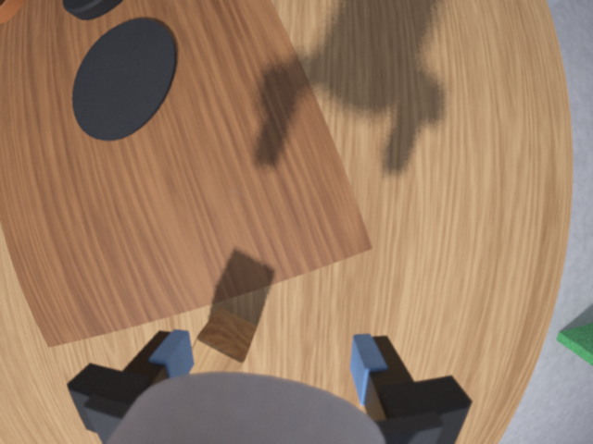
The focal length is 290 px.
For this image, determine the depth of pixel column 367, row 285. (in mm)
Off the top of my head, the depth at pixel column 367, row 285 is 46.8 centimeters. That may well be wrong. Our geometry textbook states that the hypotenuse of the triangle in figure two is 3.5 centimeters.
185mm

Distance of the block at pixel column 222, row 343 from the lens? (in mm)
153mm

